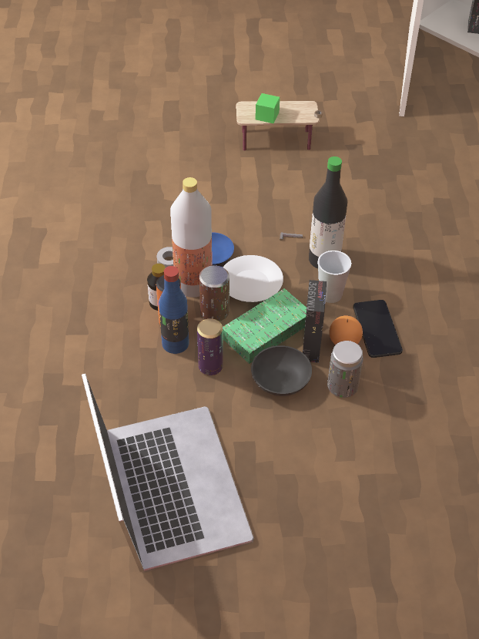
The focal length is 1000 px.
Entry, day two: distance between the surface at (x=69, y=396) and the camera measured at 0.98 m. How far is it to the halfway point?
0.49 m.
